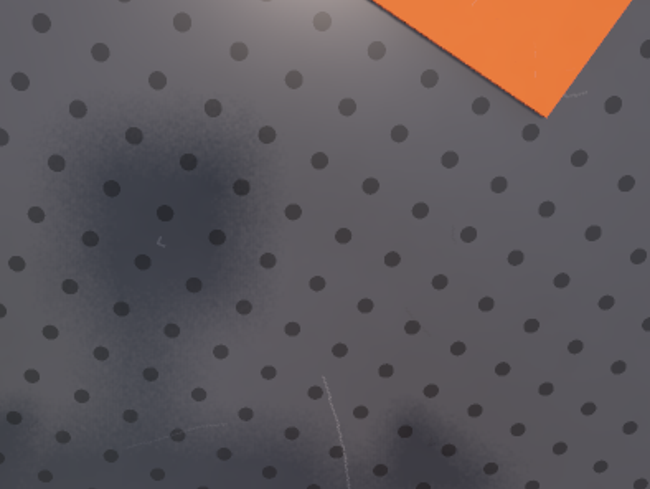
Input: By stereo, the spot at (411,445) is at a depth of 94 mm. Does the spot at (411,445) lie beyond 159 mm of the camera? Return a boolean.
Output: False
